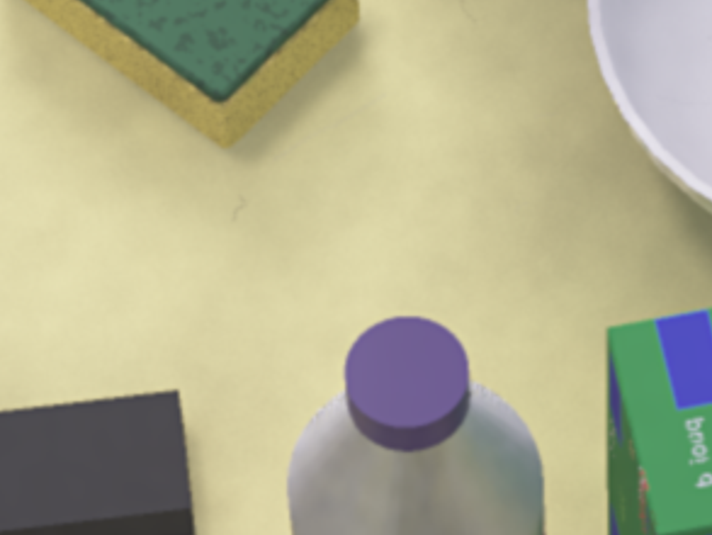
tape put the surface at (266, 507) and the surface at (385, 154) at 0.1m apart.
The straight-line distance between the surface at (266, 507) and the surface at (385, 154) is 0.1m.
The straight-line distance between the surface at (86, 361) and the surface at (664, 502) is 0.2m.
